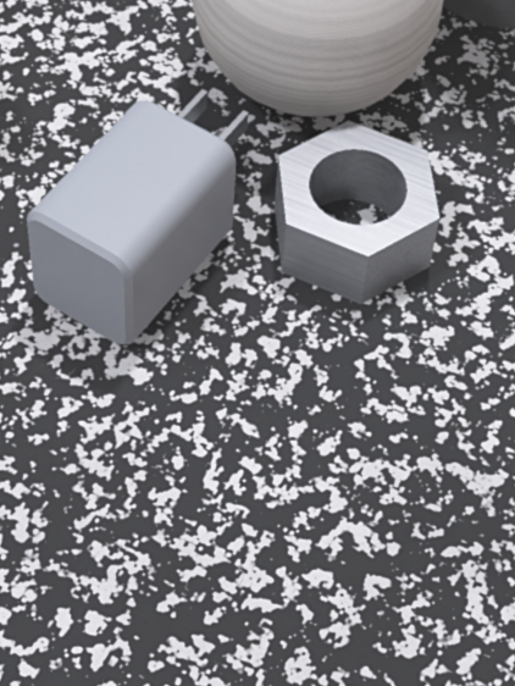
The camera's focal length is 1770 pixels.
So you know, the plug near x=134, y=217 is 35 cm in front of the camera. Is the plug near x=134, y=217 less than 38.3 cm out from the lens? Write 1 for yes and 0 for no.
1
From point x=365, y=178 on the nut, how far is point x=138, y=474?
It comes to 8.6 cm.
